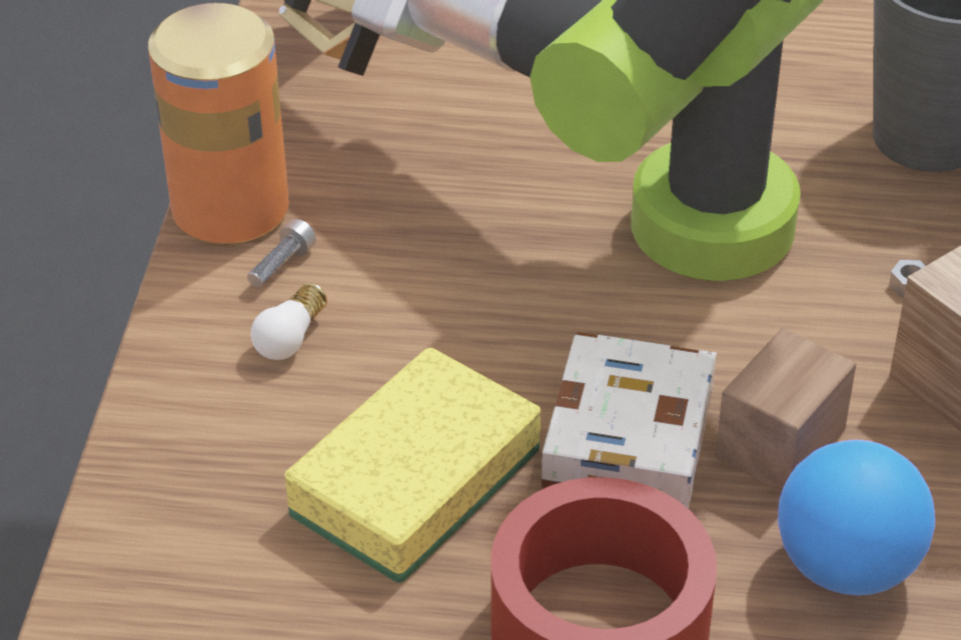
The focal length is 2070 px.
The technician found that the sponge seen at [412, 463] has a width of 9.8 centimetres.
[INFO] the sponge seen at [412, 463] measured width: 9.8 centimetres
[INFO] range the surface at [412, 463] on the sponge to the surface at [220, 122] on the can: 28.6 centimetres
